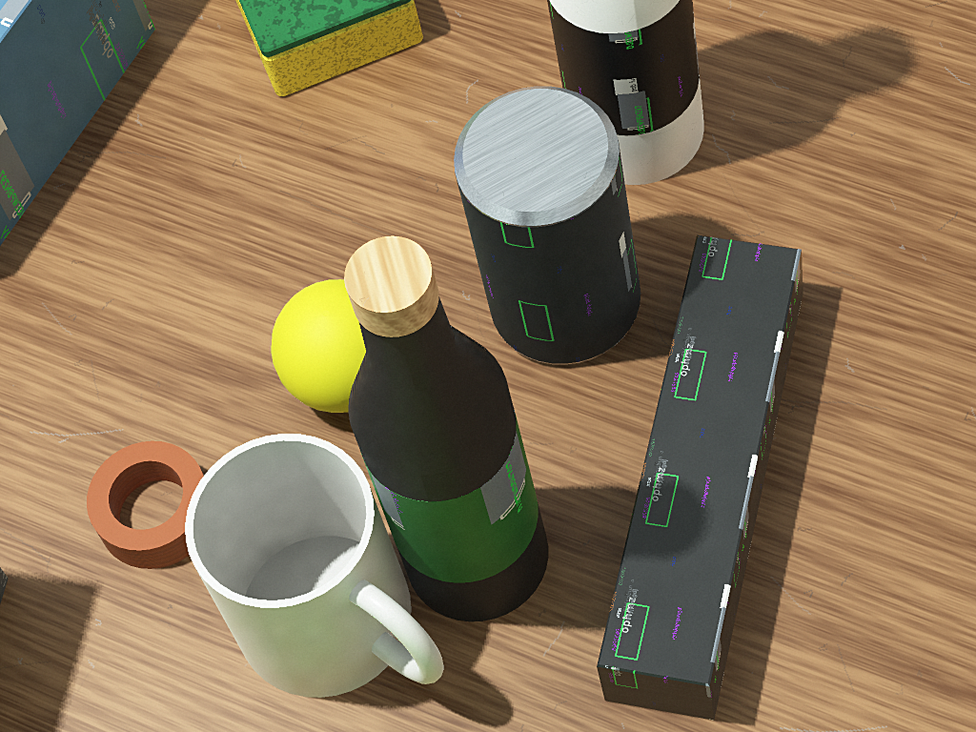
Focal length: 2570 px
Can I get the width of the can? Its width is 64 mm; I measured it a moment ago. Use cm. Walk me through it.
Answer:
Physical span ≈ 6.4 cm (given)
There's nothing to calculate: the width is 6.4 cm.
